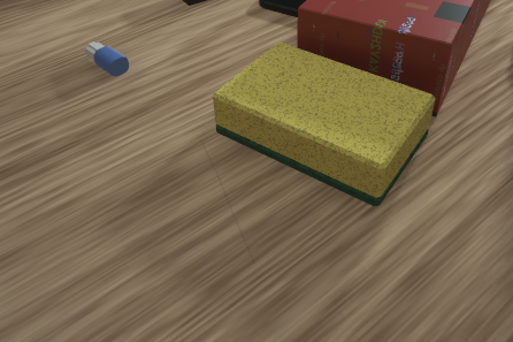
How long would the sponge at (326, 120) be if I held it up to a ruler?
115mm

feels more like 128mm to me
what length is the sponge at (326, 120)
115mm

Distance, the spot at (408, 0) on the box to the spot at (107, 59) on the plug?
215mm

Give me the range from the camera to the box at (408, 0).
353mm

